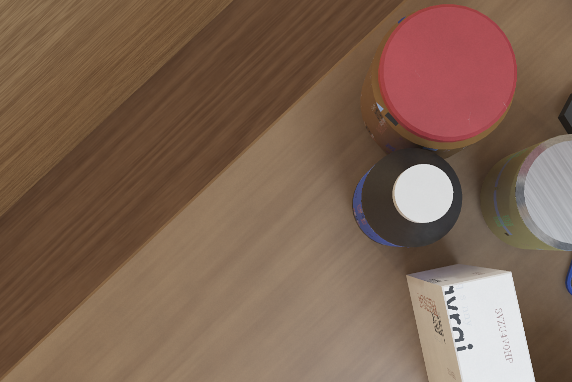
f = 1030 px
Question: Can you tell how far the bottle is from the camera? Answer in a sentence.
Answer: The camera sees the bottle at a depth of 52.8 cm.

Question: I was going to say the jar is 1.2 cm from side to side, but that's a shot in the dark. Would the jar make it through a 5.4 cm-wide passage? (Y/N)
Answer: N

